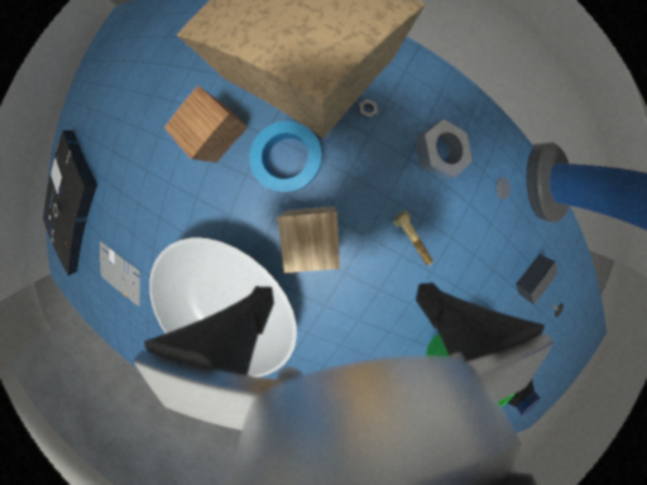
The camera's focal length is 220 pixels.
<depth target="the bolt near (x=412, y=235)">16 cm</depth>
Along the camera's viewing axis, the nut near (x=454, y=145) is 14.1 cm out.
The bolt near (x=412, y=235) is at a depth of 16 cm.
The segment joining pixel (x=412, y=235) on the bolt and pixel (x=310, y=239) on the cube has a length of 8.2 cm.
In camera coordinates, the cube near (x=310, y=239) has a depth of 13.4 cm.
